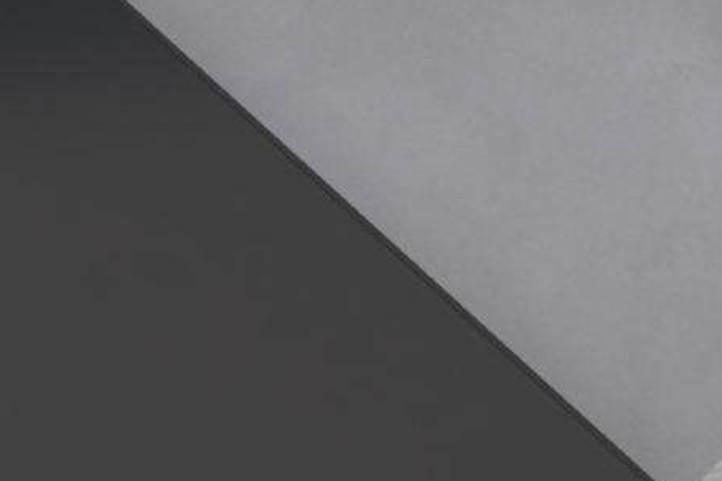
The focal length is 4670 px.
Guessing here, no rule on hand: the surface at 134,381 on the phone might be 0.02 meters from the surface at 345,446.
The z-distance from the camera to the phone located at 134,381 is 0.6 meters.
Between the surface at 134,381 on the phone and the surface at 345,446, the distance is 0.03 meters.
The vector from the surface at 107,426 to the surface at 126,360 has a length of 0.01 meters.
